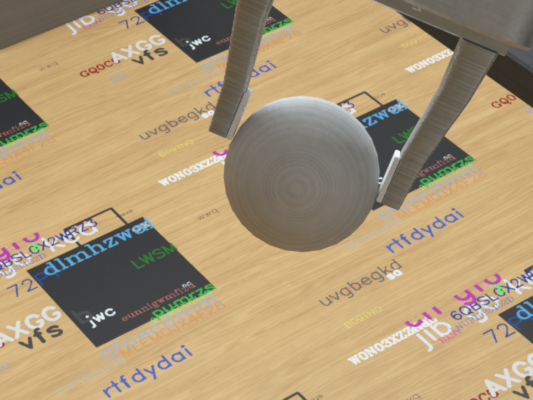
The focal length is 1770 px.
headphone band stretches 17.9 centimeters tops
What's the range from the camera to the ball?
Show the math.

Physical span ≈ 6.5 cm
Opposite edges: (235, 134), (368, 214)
Apparent span = √((368 − 235)² + (214 − 134)²) = 155 px
Distance = focal length × physical span ÷ apparent span = 1770 × 6.5 ÷ 155 = 74.2 cm
